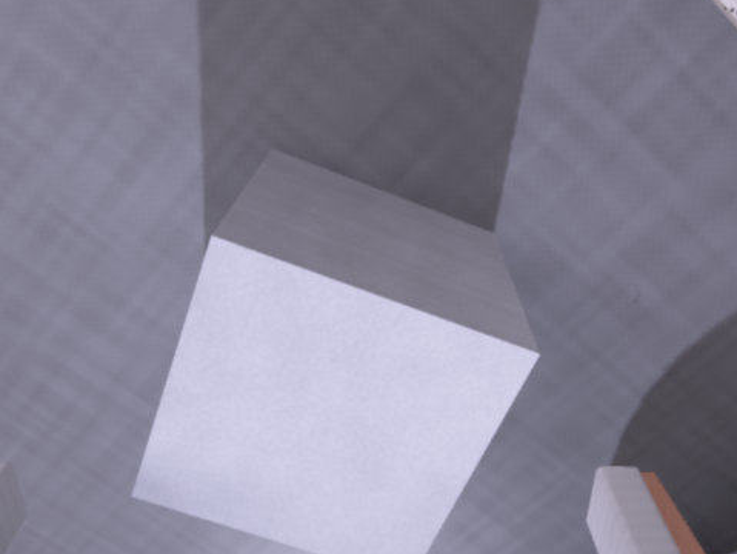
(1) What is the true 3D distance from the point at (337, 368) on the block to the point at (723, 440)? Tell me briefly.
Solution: Just about 12.7 cm.
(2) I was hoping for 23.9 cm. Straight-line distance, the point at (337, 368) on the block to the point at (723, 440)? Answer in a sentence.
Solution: The distance is about 12.7 cm.
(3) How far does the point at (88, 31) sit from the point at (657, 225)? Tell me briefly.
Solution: roughly 13.5 cm
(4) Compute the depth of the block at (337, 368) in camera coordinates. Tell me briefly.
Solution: About 11.2 cm.
